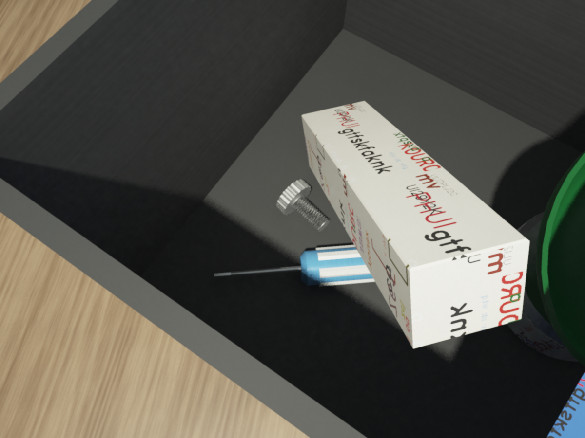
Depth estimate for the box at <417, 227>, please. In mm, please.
Around 179 mm
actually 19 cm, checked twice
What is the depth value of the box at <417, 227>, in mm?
190 mm
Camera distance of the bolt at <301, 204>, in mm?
Around 318 mm
